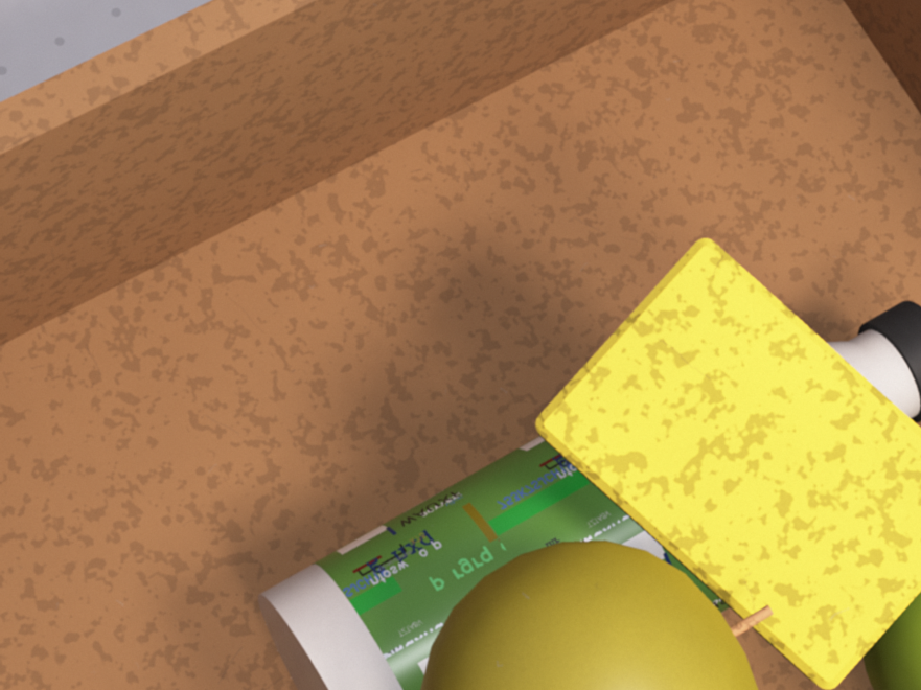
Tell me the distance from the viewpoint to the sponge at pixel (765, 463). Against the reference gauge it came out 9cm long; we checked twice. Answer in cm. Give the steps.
Actual size = 9.0 cm (as stated)
Edges: (617, 330), (913, 597)
Size in pixels = sqrt((913 - 617)^2 + (597 - 330)^2) = 399 px
Focal length ≈ 2530 px
Depth = focal length * actual size / size in pixels = 2530 * 9.0 / 399 = 57.1 cm
